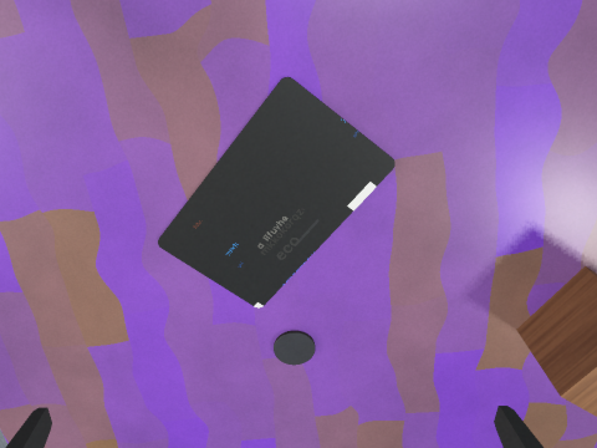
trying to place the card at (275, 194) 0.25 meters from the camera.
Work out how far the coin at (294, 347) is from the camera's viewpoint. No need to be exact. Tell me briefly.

Around 0.23 meters.

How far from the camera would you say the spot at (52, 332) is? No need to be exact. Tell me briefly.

Somewhere near 0.23 meters.

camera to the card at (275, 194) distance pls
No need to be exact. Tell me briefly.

Depth: 0.2 meters.

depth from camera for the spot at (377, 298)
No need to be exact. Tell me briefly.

That's 0.23 meters.

